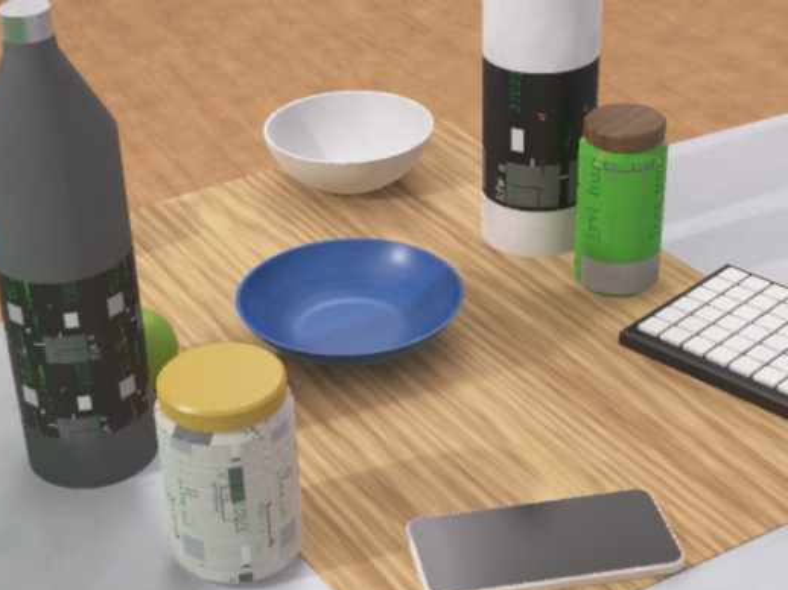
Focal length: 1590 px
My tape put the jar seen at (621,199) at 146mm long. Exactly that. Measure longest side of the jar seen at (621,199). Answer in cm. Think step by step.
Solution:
True size ≈ 14.6 cm, as given
There's nothing to calculate: the length is 14.6 cm.
